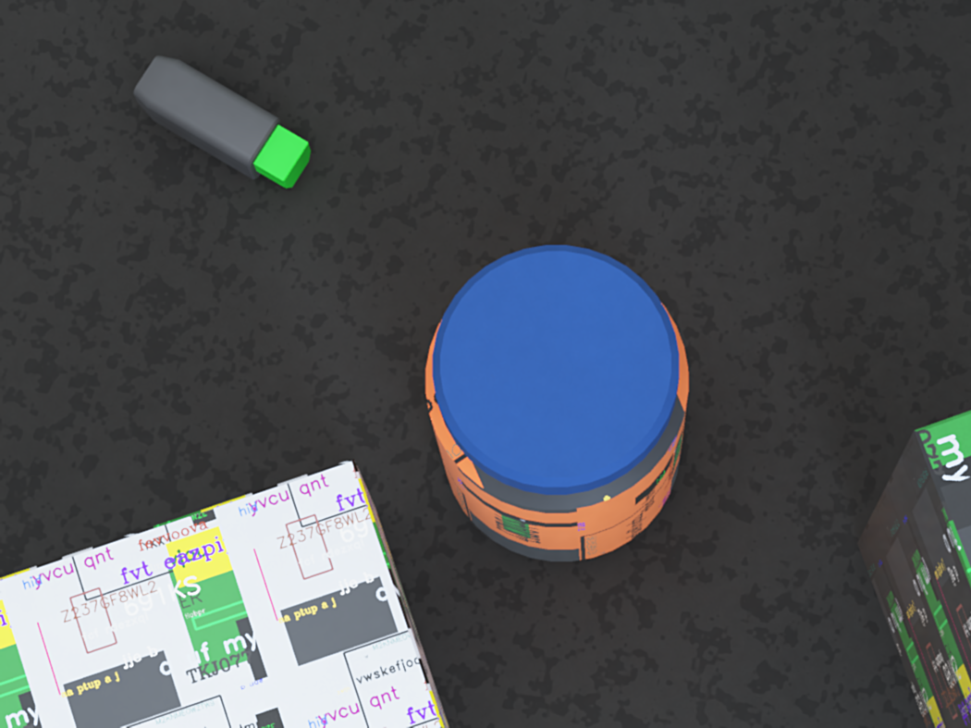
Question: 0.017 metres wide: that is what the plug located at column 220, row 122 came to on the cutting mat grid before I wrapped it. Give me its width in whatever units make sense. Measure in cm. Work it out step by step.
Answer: Actual size = 1.7 cm (from the question)
No estimate is needed, so the answer is 1.7 cm.
